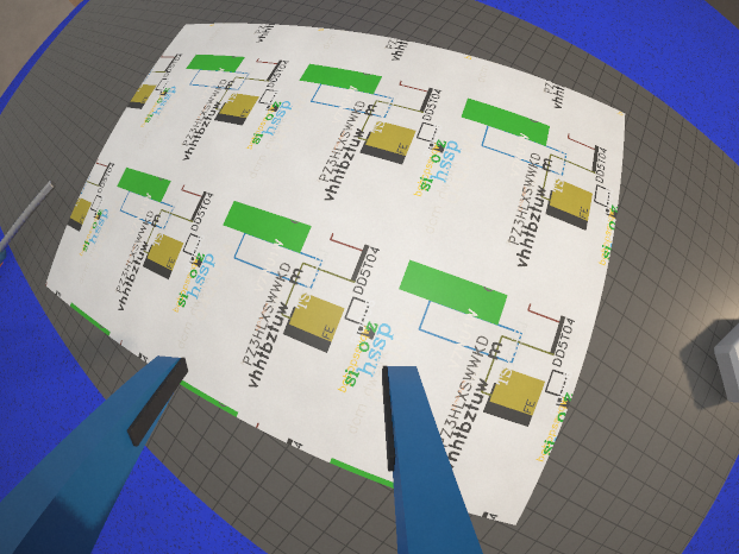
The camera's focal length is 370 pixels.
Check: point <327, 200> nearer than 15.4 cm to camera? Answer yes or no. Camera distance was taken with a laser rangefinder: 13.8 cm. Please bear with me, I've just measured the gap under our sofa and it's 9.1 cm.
yes
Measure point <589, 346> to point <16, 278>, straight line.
~30.8 cm
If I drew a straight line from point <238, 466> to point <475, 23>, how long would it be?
~22.6 cm
